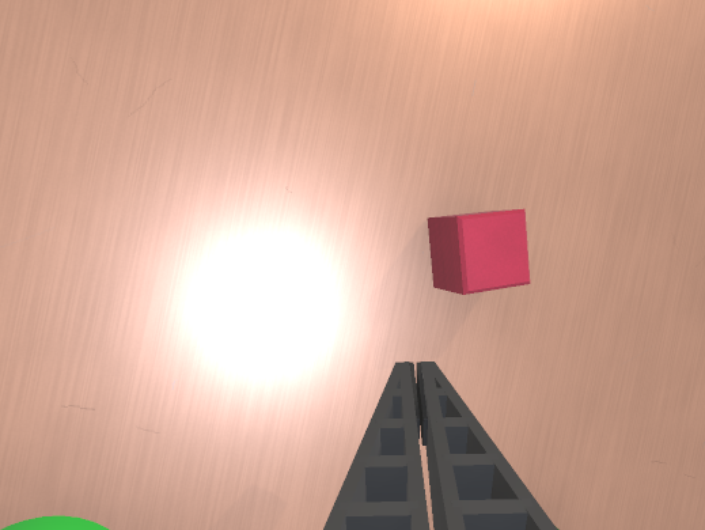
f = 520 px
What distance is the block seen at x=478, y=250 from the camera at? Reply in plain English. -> The block seen at x=478, y=250 sits 18 centimeters from the camera.
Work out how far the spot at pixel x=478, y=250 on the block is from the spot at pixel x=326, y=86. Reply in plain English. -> Going straight from the spot at pixel x=478, y=250 on the block to the spot at pixel x=326, y=86 covers 8.1 centimeters.
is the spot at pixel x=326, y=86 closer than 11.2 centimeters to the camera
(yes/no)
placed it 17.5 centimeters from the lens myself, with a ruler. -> no
